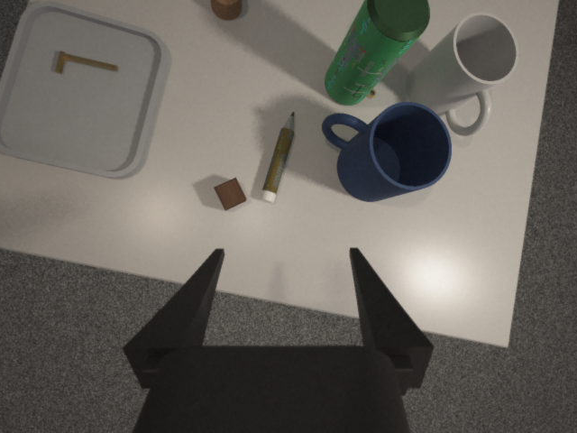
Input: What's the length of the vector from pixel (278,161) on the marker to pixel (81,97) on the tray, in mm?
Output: 204mm
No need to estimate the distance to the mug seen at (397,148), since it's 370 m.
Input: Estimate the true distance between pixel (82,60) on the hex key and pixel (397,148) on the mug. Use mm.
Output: 338mm
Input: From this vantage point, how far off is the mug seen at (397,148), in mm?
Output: That 370 m doesn't fit this picture. I'd estimate 371mm.
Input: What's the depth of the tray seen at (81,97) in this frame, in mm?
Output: 333mm
